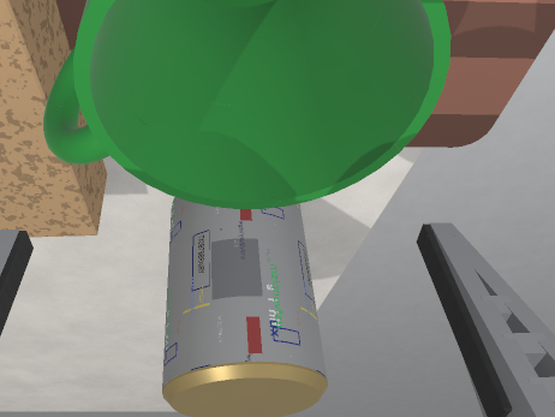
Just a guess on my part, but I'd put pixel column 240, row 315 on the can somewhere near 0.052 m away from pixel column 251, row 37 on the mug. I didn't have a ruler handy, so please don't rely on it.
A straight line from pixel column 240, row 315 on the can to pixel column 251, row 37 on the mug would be 0.11 m long.
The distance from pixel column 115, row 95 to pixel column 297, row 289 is 0.138 m.
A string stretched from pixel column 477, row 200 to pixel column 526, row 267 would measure 0.608 m.
